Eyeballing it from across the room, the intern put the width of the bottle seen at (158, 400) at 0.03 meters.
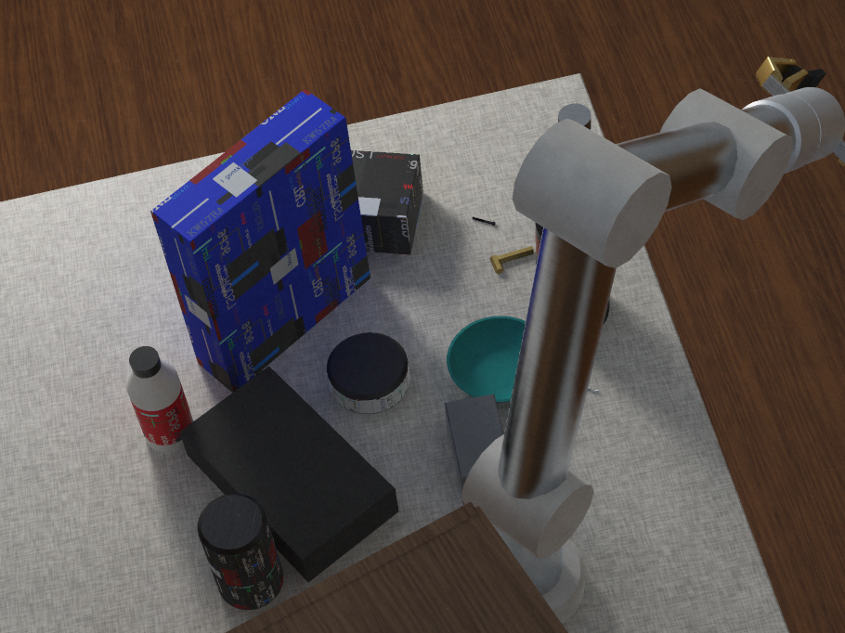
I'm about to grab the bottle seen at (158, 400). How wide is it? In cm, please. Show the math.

Depth ≈ 173.8 cm
Endpoints: (133, 407), (183, 390)
Apparent size = √((183 - 133)² + (407 - 390)²) = 53 px
Focal length ≈ 1730 px
Physical size = depth · apparent size / focal length = 173.8 · 53 / 1730 = 5.3 cm
